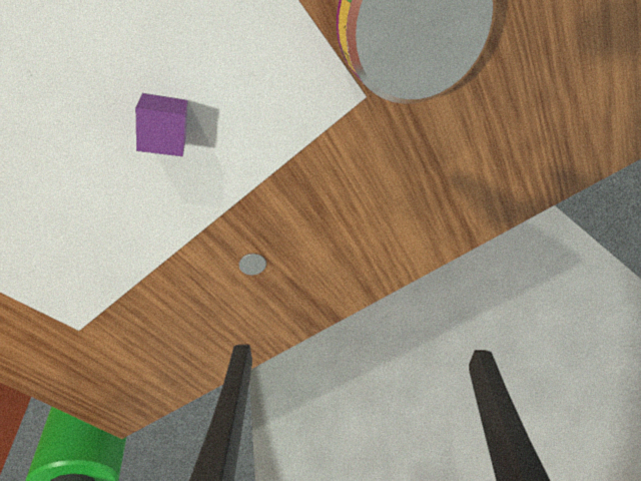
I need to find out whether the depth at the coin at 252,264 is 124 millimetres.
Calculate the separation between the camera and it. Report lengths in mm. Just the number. 346
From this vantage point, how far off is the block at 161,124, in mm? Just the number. 242
